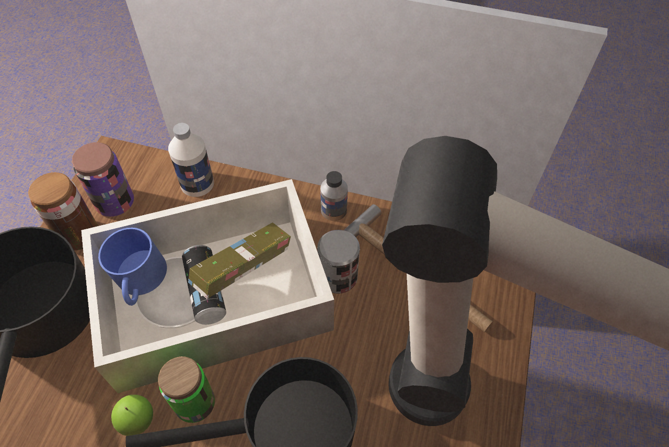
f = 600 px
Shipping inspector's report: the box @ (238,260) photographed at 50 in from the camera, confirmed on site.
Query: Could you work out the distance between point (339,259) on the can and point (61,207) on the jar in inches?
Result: 24.4 in
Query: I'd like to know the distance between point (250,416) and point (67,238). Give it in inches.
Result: 24.2 in
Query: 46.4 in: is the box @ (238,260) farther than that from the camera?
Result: Yes
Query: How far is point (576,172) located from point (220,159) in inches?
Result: 73 in
